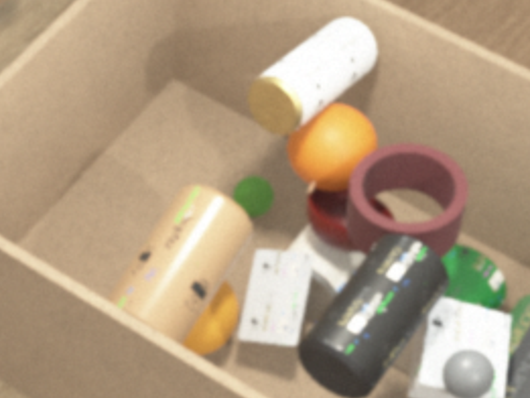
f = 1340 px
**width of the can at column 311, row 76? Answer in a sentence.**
My estimate is 2 inches.

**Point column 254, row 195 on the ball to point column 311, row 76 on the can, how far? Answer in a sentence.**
They're about 7.5 inches apart.

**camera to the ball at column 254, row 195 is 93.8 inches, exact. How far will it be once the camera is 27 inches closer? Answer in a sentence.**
That comes to 66.8 inches.

